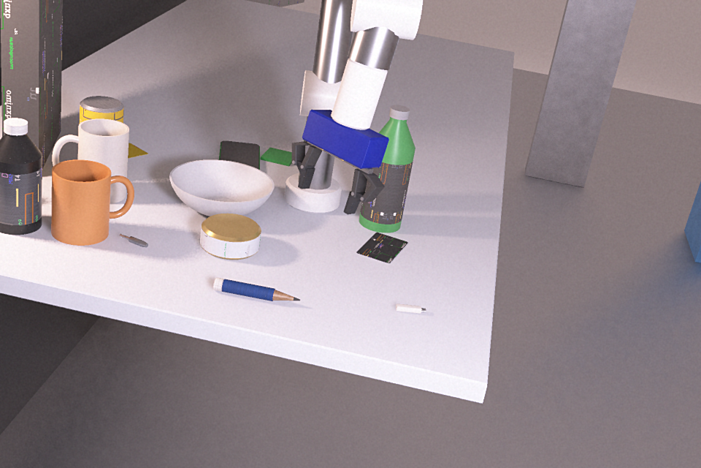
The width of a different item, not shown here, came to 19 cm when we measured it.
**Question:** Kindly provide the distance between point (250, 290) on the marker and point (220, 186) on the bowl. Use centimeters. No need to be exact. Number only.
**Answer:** 33

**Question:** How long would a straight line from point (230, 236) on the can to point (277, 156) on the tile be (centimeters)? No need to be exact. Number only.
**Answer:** 39

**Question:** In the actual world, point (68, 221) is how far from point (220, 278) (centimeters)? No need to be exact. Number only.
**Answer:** 23

